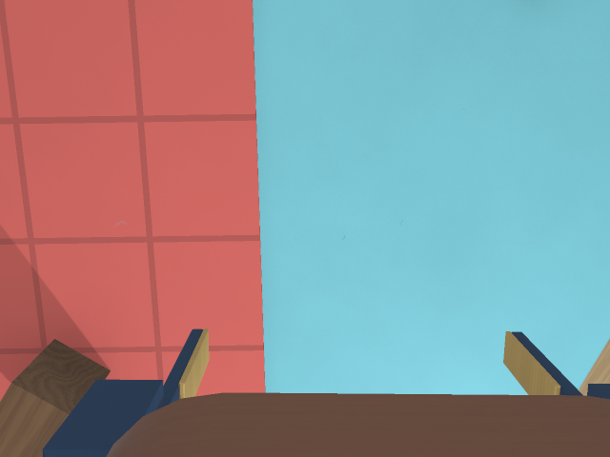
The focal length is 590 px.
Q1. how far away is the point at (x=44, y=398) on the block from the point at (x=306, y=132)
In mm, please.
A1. 147 mm

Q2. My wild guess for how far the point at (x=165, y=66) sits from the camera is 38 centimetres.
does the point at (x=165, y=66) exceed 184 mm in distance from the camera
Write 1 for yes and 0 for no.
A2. 1

